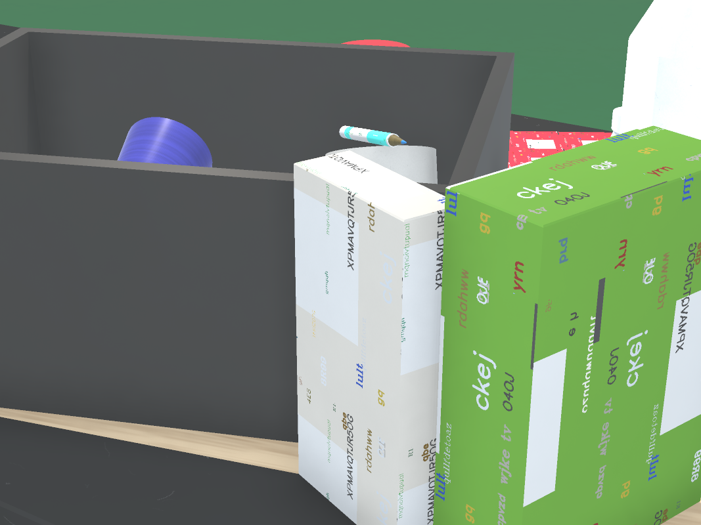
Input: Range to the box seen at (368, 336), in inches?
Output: Somewhere near 24.7 inches.
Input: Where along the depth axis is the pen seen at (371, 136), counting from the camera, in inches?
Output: About 35.1 inches from the camera.
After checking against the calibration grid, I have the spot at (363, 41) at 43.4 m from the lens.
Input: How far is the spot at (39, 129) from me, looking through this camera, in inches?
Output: I'd say 40.7 inches.
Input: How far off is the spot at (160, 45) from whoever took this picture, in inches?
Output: 38.6 inches or so.
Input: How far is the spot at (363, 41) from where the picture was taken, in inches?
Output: I think there's been a mix-up: it looks like 43.4 inches, not 43.4 m.
